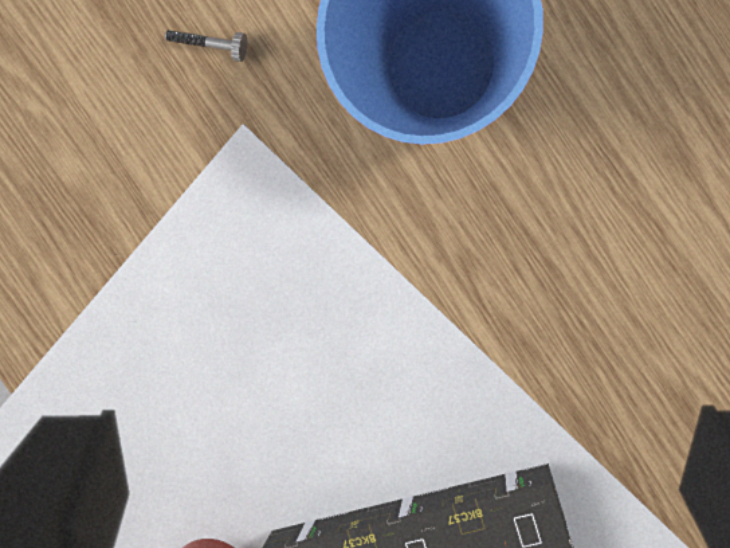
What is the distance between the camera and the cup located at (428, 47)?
41.5 cm.
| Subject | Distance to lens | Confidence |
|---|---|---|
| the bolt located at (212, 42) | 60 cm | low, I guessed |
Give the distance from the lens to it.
42.3 cm.
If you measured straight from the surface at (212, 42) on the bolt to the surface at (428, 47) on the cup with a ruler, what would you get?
11 cm.
